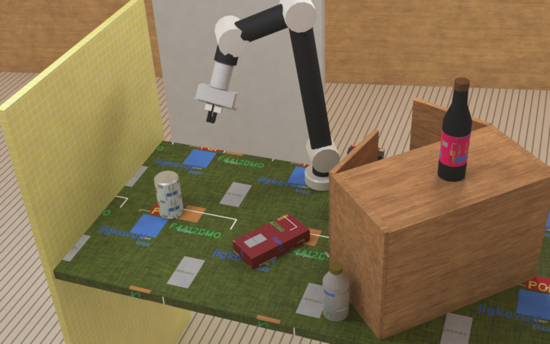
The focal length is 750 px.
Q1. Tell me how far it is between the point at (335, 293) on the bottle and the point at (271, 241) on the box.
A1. ~0.29 m

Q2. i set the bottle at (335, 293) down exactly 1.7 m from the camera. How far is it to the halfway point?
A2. It works out to 0.85 m.

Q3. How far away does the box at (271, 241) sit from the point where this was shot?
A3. It's 1.93 m away.

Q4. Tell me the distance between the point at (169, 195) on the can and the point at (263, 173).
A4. Straight line: 0.33 m.

